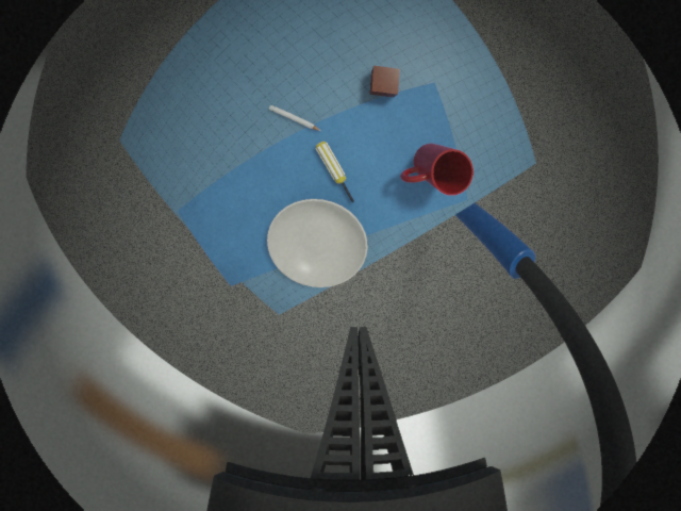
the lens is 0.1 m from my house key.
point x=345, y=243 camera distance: 0.442 m
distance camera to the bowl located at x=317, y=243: 0.446 m
